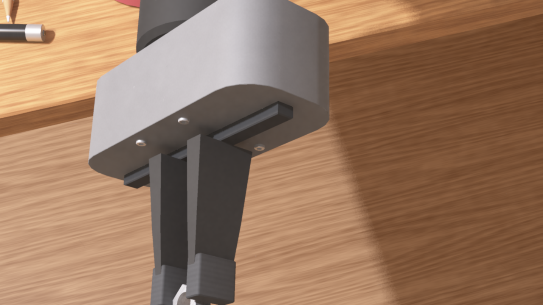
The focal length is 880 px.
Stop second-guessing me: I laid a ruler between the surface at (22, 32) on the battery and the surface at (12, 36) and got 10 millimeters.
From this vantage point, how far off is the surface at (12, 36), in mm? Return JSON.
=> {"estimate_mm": 793}
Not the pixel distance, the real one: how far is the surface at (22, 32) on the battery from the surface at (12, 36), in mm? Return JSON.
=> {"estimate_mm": 10}
